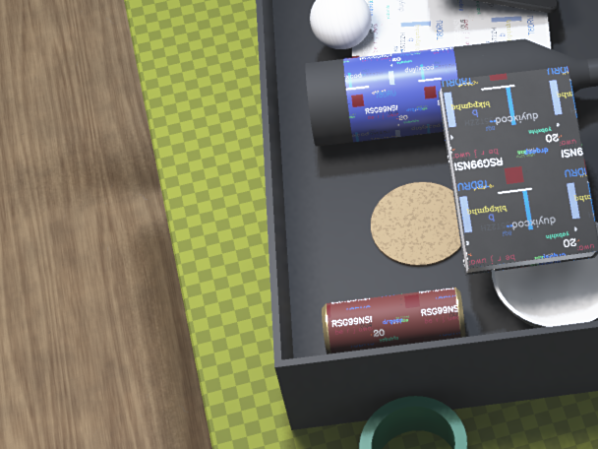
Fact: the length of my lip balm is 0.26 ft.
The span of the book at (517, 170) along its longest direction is 0.6 ft.
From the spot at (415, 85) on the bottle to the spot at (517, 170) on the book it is 0.5 ft.
